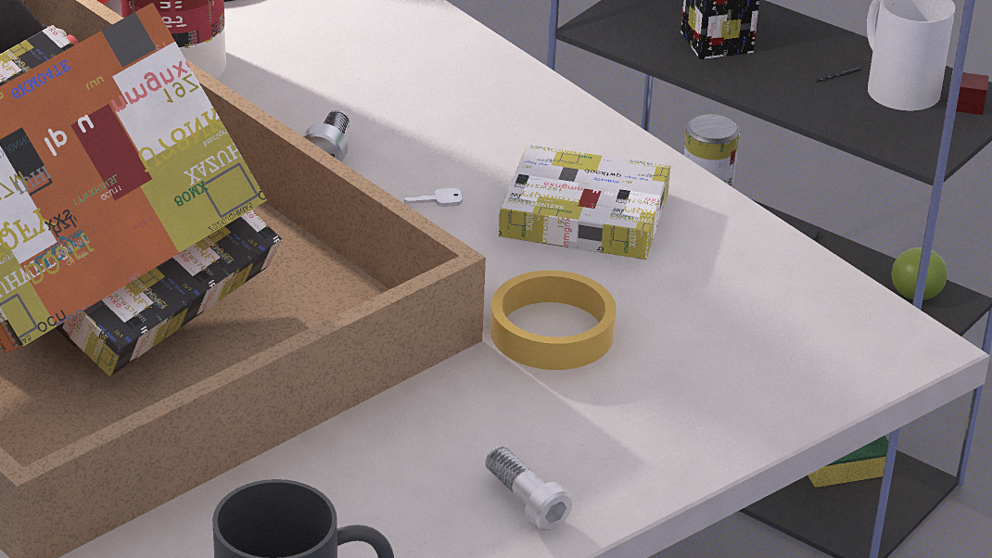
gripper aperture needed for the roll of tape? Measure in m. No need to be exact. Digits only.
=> 0.1
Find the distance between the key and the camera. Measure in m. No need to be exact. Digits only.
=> 1.9
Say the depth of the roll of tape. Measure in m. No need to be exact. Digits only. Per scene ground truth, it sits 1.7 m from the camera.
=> 1.7
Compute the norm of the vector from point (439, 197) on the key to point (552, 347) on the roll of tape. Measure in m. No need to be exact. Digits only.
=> 0.2
